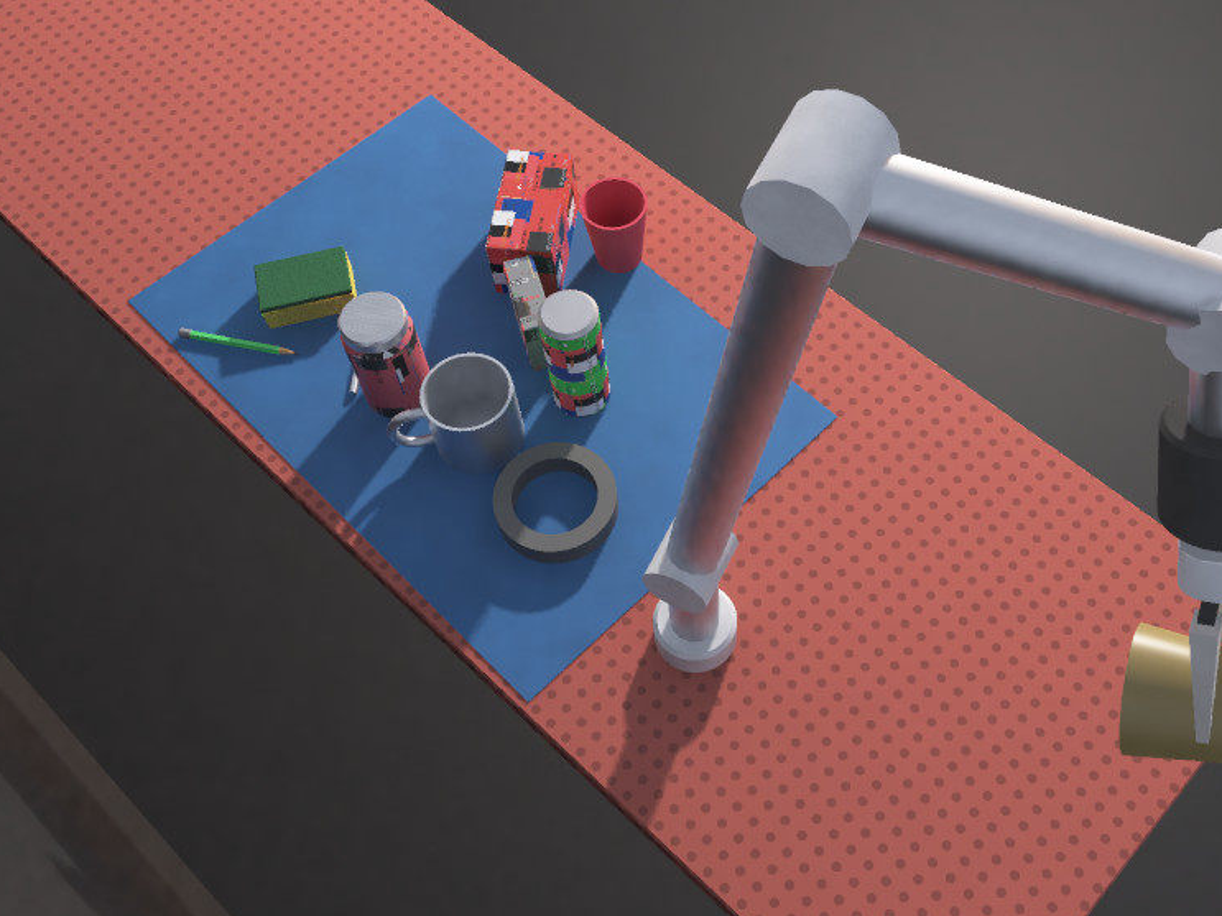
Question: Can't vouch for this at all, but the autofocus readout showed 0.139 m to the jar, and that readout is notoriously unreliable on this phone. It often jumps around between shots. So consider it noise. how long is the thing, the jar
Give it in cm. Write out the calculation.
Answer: Depth ≈ 121.1 cm
Opposite edges: (363, 293), (404, 410)
Span in the image = √((404 − 363)² + (410 − 293)²) = 124 px
Focal length ≈ 1360 px
Real span = depth × span in the image ÷ focal length = 121.1 × 124 ÷ 1360 = 11.0 cm
